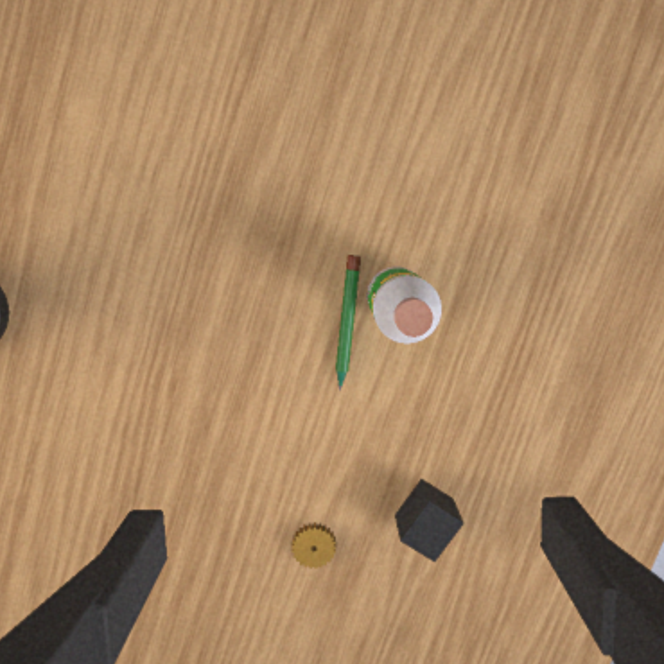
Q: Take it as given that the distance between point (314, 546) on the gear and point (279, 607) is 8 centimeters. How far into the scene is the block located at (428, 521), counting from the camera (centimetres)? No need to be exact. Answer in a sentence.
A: That's 54 centimeters.
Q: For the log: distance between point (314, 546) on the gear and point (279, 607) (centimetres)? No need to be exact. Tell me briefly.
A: 8 centimeters, as you mentioned.
